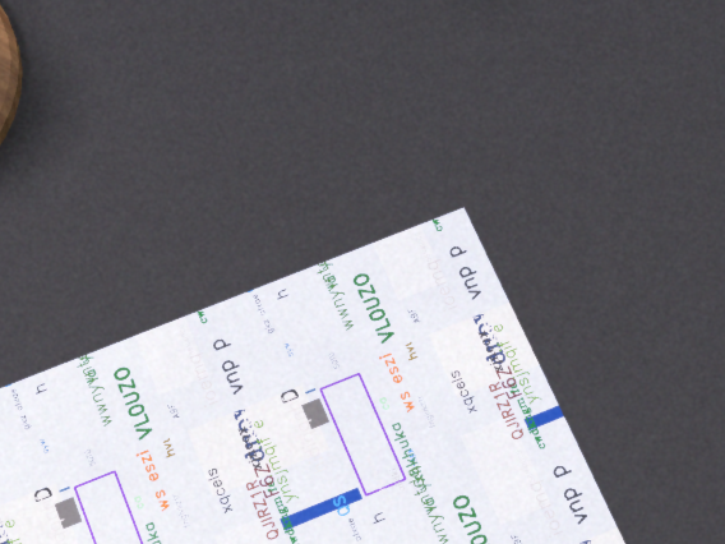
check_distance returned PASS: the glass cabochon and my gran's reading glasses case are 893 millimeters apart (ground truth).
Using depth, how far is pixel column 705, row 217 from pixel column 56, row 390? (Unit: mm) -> 288 millimeters.
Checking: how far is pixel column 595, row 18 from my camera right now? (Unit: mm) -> 982 millimeters.
